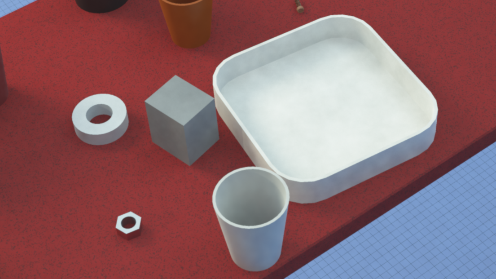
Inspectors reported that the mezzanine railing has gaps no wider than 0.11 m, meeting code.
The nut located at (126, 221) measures 0.03 m across.
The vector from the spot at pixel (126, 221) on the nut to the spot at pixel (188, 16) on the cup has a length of 0.28 m.
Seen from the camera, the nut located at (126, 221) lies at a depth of 1.19 m.
